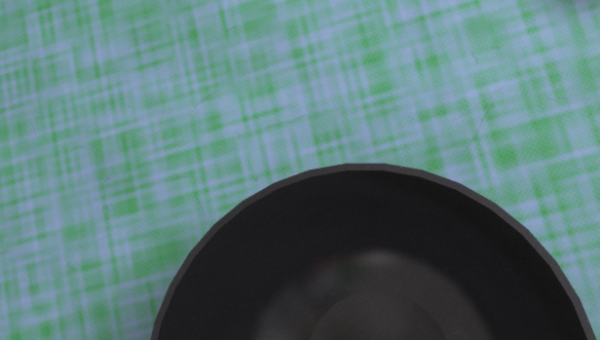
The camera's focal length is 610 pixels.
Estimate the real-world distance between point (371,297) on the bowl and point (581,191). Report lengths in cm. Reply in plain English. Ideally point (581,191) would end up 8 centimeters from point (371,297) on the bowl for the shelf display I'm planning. Close to 11.5 centimeters.
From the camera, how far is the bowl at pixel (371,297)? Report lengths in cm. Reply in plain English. Close to 30.2 centimeters.
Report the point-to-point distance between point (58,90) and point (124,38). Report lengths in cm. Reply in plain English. About 4.9 centimeters.
